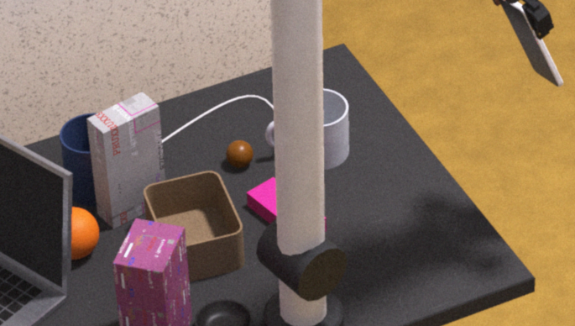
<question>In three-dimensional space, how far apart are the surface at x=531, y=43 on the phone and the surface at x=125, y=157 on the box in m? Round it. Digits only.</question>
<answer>0.6</answer>
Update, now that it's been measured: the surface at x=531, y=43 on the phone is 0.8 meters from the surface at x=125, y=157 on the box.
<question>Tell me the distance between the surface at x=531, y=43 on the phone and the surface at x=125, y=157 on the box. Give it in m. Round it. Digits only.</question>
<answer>0.8</answer>
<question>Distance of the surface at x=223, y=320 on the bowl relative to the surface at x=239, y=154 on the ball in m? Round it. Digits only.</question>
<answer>0.4</answer>
